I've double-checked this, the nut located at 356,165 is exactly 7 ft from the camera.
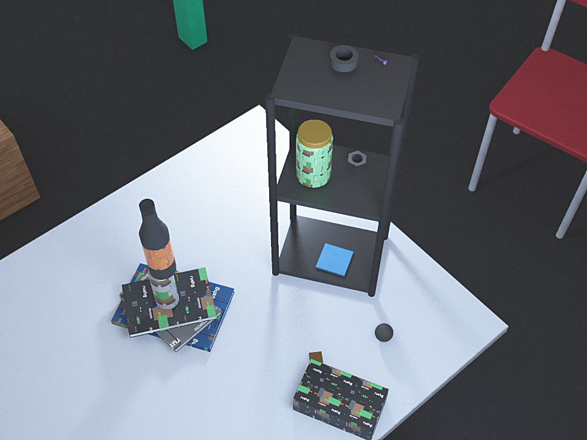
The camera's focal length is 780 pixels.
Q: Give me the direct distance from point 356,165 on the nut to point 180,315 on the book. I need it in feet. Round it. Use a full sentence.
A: The distance from point 356,165 on the nut to point 180,315 on the book is 2 ft.
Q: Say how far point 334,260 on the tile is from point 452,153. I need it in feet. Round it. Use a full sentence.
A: Taking depth into account, point 334,260 on the tile and point 452,153 are 6 ft apart.
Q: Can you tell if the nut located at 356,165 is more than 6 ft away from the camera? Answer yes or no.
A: yes
